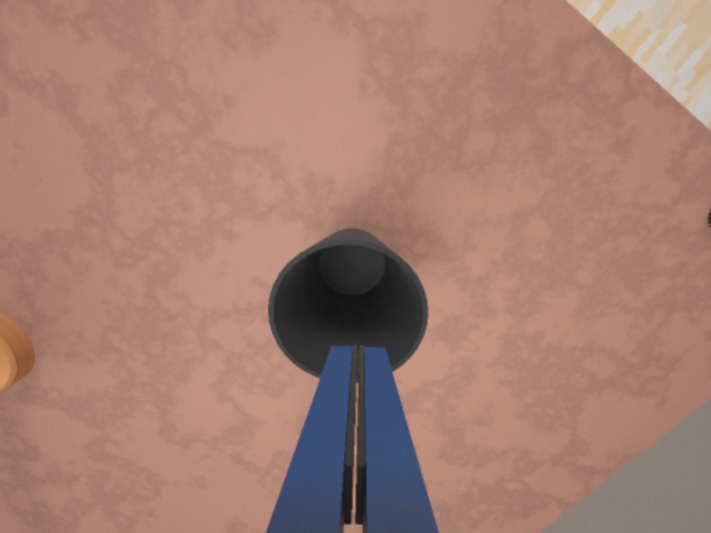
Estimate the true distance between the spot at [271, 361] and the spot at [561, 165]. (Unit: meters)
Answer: Approximately 0.311 m.
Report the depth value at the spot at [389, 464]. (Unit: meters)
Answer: Approximately 0.056 m.
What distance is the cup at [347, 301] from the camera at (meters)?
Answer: Approximately 0.261 m.
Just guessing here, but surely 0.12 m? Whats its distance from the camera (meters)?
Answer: Approximately 0.261 m.
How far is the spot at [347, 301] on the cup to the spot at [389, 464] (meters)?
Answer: Approximately 0.206 m.
